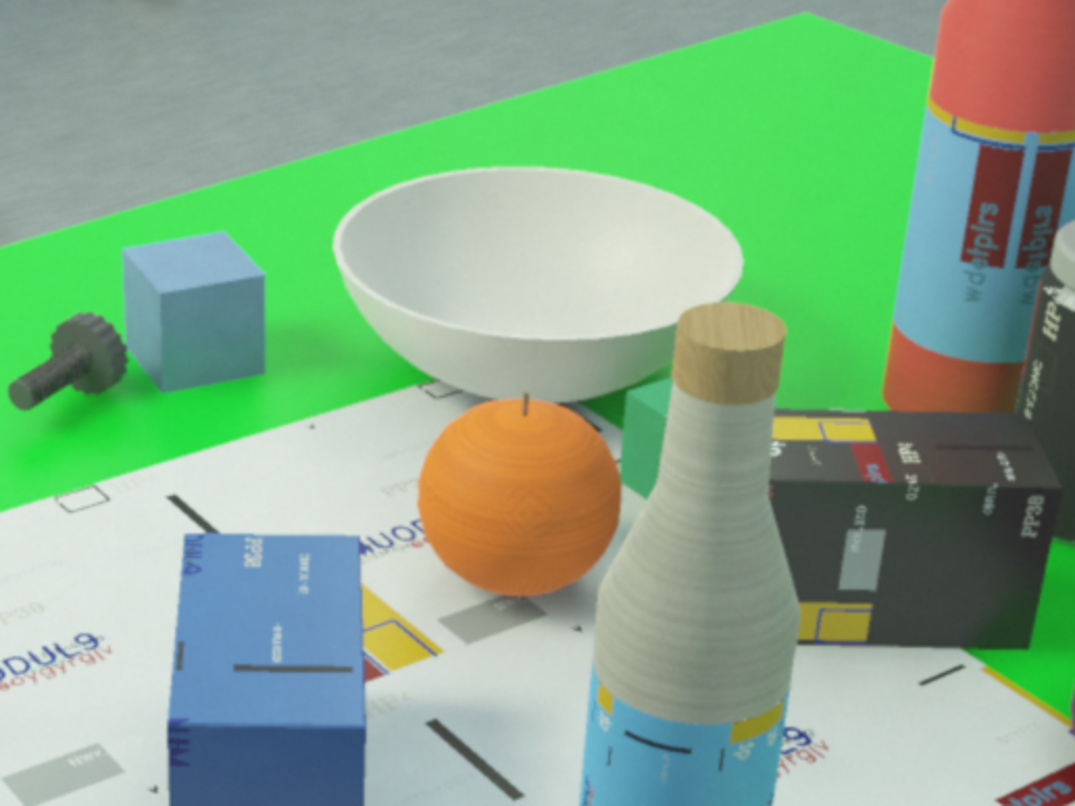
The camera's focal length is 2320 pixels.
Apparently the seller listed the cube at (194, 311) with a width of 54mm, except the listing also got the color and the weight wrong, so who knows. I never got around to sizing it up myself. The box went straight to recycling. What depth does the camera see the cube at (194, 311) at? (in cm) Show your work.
Real span ~ 7.1 cm
Endpoints: (126, 323), (266, 300)
Span in pixels = sqrt((266 - 126)**2 + (323 - 300)**2) = 142 px
Depth = focal length * real span / span in pixels = 2320 * 7.1 / 142 = 116.0 cm
